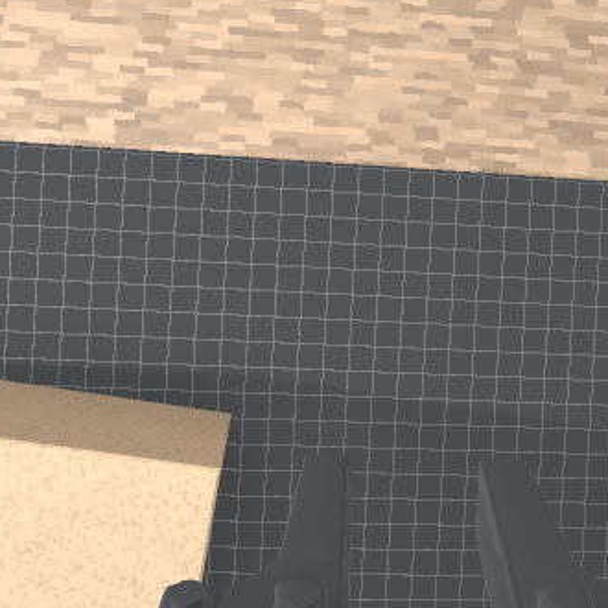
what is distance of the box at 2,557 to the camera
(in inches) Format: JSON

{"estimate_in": 9.5}

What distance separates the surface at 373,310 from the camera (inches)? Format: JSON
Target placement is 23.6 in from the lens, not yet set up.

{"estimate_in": 12.4}

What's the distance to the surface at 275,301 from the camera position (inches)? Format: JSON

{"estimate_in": 12.3}

